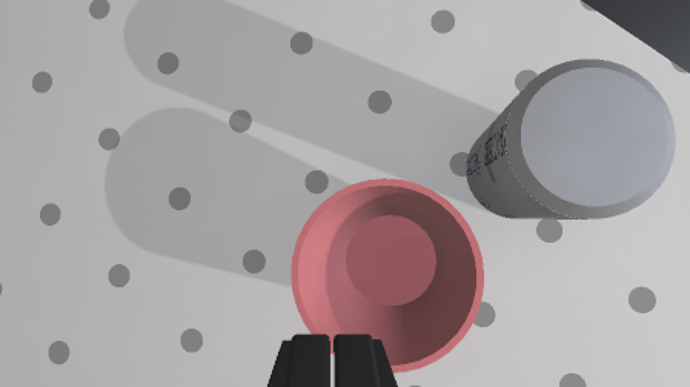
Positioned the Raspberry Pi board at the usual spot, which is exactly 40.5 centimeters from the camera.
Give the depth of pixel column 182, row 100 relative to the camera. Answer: Approx. 33.8 centimeters.
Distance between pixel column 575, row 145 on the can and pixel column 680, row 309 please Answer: Approx. 17.5 centimeters.
